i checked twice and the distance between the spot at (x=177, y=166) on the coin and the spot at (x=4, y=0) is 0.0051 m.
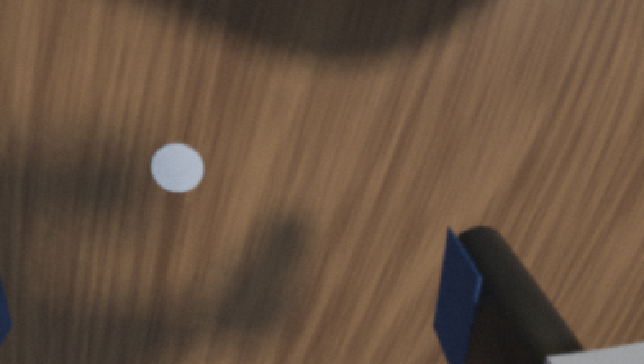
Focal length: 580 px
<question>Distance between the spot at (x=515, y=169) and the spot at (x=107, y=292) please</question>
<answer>0.165 m</answer>
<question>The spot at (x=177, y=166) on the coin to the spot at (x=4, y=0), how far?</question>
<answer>I think there's been a mix-up: it looks like 0.084 m, not 0.0051 m.</answer>
